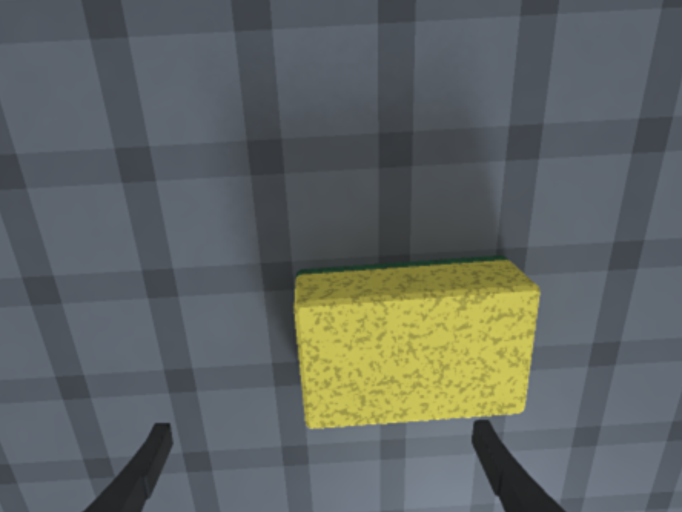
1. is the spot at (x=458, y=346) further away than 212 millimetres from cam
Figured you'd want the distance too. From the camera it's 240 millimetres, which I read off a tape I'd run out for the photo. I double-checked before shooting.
Yes
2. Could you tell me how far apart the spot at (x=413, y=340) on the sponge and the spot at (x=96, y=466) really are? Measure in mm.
Measured in 3D, the distance from the spot at (x=413, y=340) on the sponge to the spot at (x=96, y=466) is 246 millimetres.
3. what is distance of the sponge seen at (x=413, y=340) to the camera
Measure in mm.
The sponge seen at (x=413, y=340) sits 237 millimetres from the camera.
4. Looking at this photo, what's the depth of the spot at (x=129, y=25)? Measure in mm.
The range from the camera to the spot at (x=129, y=25) is 217 millimetres.
